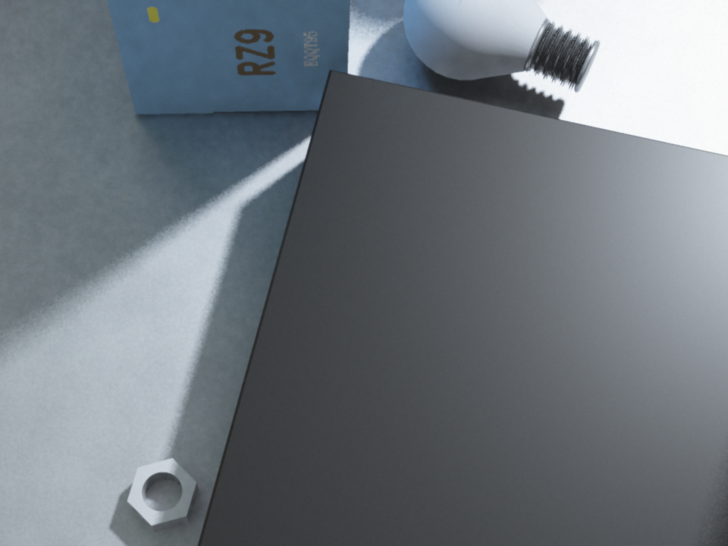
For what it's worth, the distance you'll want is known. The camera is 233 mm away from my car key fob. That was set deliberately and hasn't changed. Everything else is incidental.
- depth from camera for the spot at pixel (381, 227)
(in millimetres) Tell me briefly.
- Roughly 372 mm from the viewpoint.
